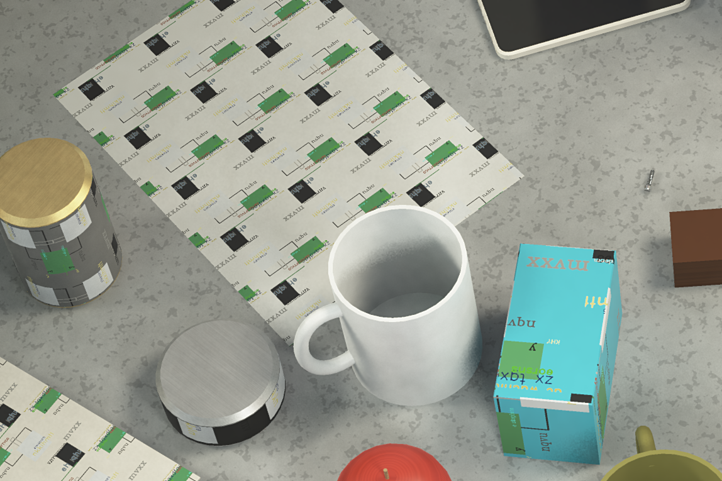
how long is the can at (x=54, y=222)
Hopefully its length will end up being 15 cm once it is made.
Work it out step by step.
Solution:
Distance from the camera ~ 192.6 cm
Edge pixels: (24, 142), (83, 304)
Size in the image = sqrt((83 - 24)**2 + (304 - 142)**2) = 172 px
Focal length ~ 2780 px
Real size = distance from the camera * size in the image / focal length = 192.6 * 172 / 2780 = 11.9 cm
